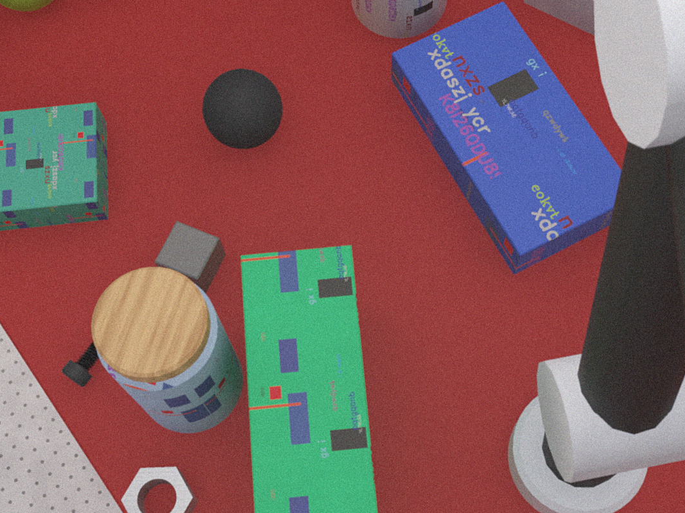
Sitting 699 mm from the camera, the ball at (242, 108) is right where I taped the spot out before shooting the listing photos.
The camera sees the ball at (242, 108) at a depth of 699 mm.
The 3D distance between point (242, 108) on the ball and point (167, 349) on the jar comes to 214 mm.
